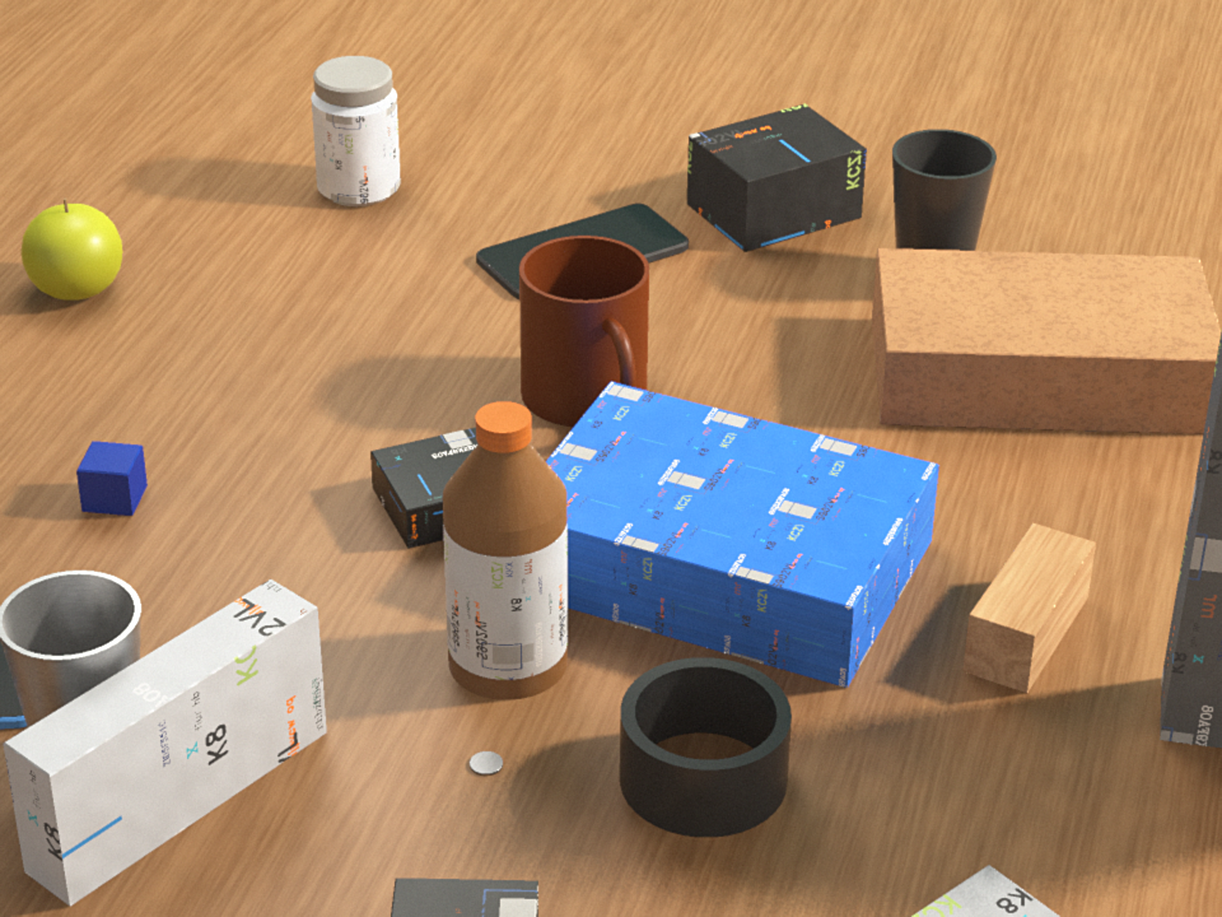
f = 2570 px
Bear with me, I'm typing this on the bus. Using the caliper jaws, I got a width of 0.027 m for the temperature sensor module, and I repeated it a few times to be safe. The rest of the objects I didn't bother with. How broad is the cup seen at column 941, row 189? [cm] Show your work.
Distance: about 176.2 cm
Endpoints: (894, 189), (989, 189)
Size in pixels = 989 - 894 = 95 px
True size = distance * size in pixels / focal length = 176.2 * 95 / 2570 = 6.5 cm
